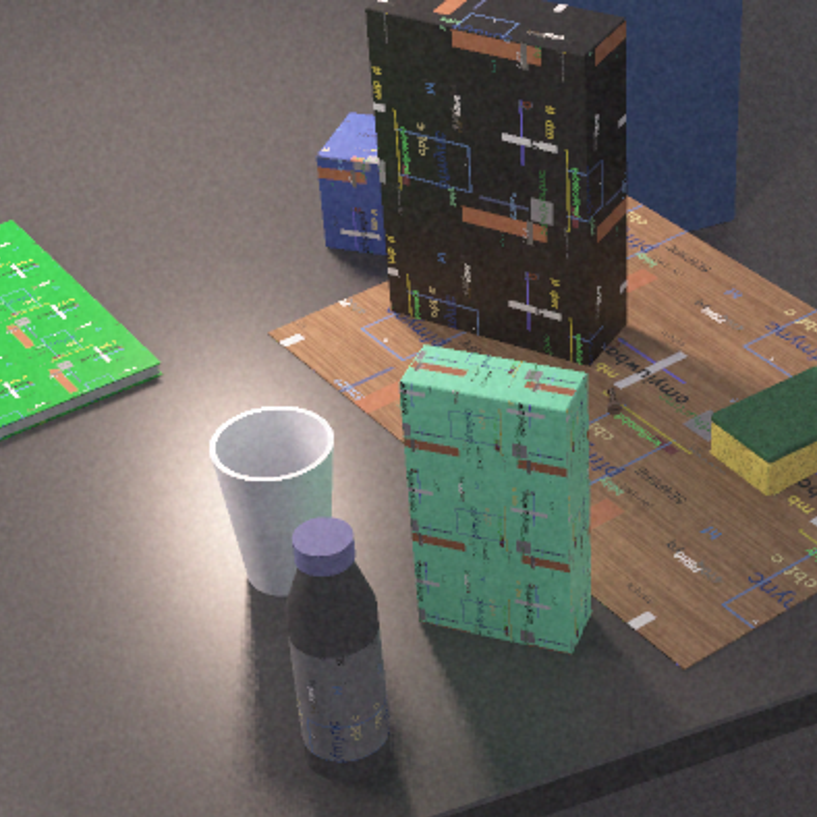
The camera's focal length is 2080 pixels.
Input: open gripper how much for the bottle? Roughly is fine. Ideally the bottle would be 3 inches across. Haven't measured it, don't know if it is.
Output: Roughly 2 inches
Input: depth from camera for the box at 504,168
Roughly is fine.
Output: Roughly 51 inches
